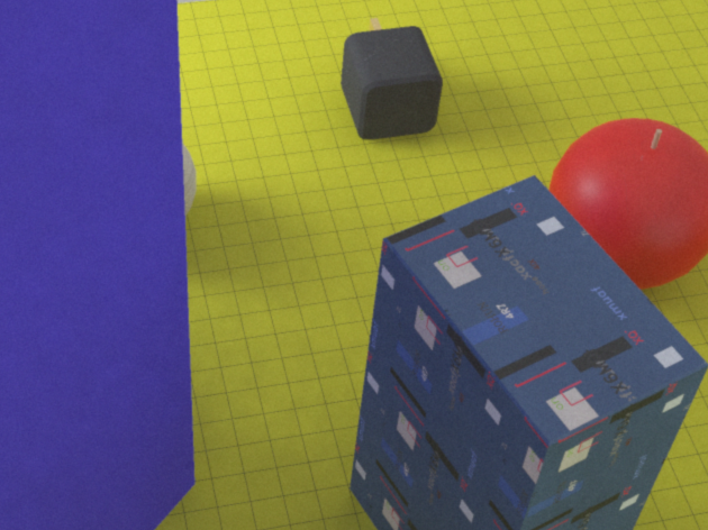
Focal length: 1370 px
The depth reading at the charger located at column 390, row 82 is 0.69 m.
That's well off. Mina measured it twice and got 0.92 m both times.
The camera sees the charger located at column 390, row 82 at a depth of 0.92 m.
